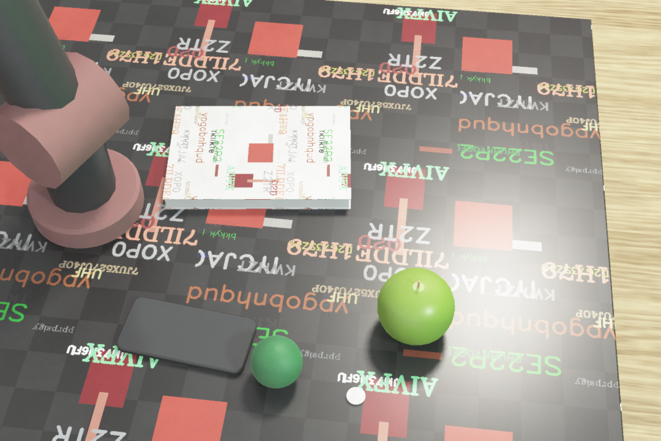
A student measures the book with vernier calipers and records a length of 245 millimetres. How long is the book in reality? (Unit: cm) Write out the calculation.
True size ≈ 24.5 cm (given)
Answer: 24.5 cm
